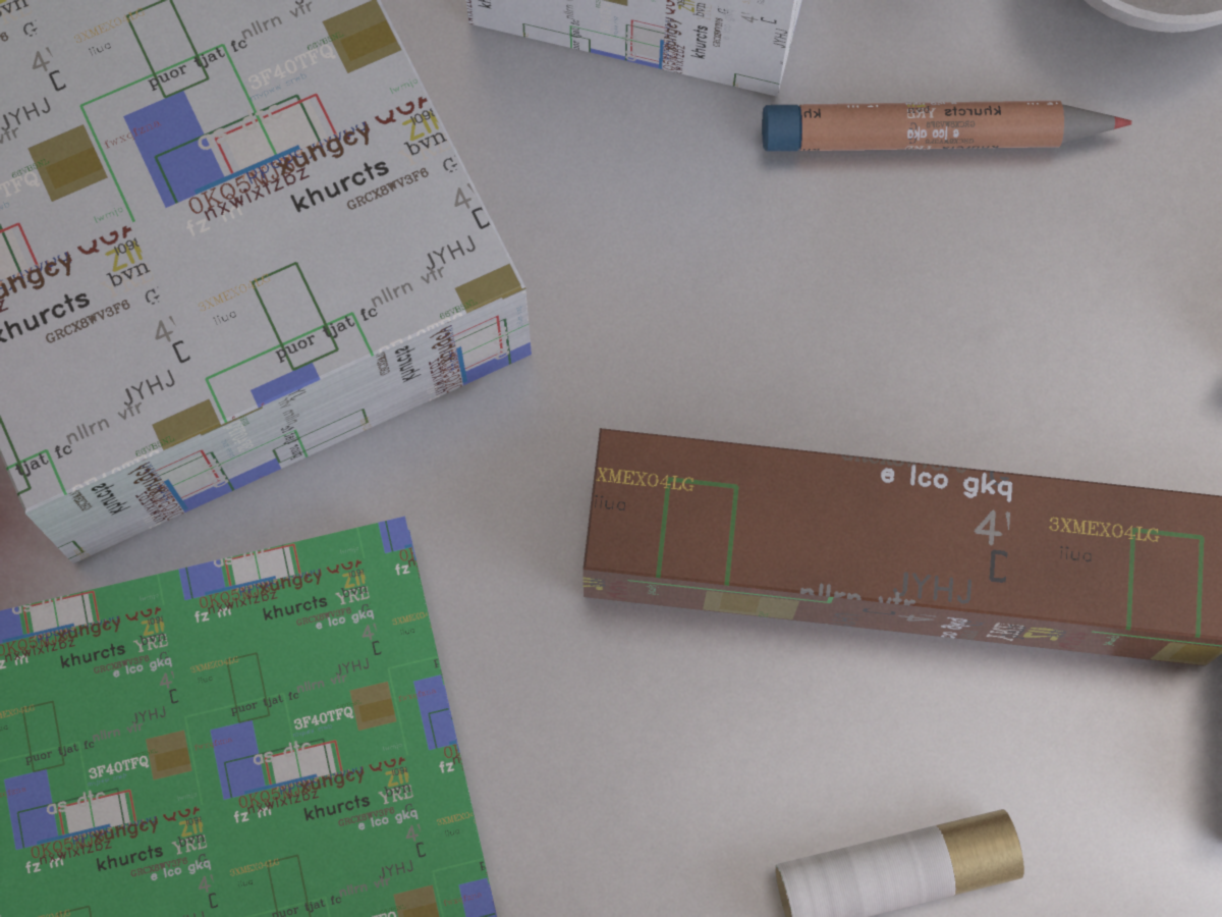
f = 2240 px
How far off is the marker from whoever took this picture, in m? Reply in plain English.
The marker sits 0.722 m from the camera.

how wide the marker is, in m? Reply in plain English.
The width of the marker is 0.015 m.

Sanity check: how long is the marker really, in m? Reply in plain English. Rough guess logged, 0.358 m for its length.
The true length of the marker, not its pixel size, is 0.121 m.

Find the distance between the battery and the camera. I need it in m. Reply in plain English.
In camera coordinates, the battery has a depth of 0.648 m.

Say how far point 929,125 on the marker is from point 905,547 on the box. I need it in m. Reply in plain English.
The Euclidean distance from point 929,125 on the marker to point 905,547 on the box measures 0.149 m.

